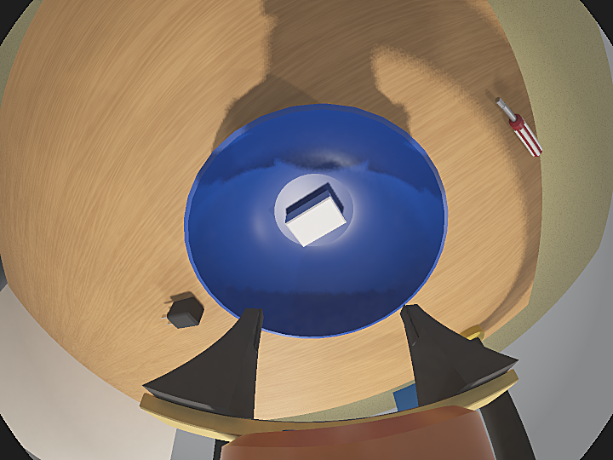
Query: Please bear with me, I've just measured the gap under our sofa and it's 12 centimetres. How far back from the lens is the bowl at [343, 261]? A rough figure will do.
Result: about 21 centimetres
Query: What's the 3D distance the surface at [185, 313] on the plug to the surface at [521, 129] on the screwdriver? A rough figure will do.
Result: about 42 centimetres
